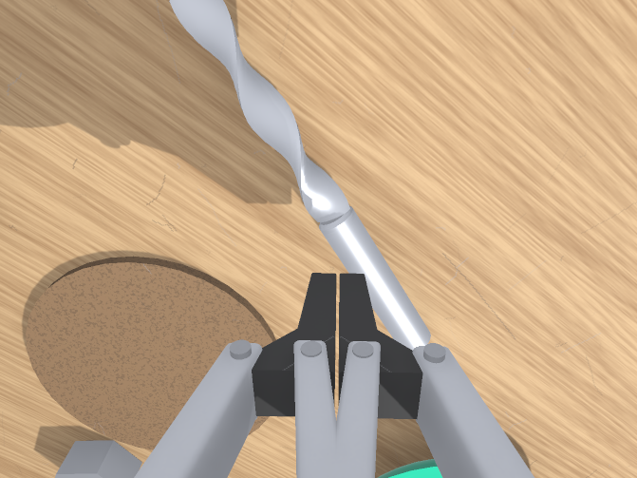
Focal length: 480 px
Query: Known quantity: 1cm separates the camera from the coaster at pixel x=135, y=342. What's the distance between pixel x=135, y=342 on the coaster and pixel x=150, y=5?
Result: around 12cm
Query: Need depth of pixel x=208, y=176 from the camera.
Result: around 15.4cm
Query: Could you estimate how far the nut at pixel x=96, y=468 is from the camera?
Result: around 20.9cm
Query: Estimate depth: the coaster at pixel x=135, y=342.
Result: That 1cm doesn't fit this picture. I'd estimate 18.6cm.
